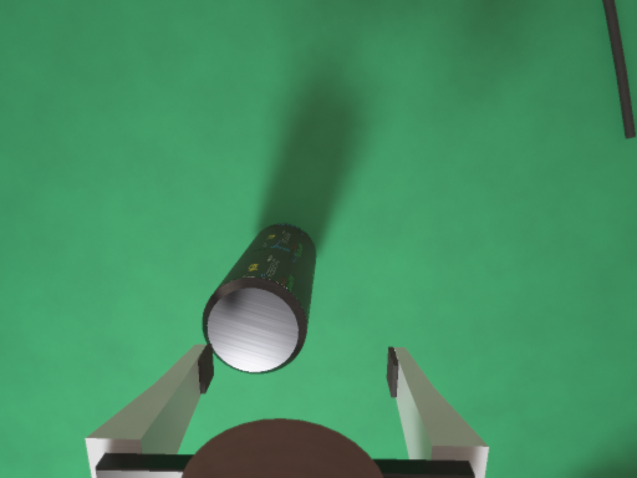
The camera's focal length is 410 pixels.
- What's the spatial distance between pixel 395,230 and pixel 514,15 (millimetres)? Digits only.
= 171
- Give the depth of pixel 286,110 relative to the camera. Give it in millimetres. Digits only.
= 302
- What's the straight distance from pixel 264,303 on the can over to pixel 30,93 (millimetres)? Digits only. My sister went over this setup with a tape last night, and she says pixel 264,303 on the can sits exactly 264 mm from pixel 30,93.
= 264
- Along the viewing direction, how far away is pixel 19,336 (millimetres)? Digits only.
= 361
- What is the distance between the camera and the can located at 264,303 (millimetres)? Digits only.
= 198
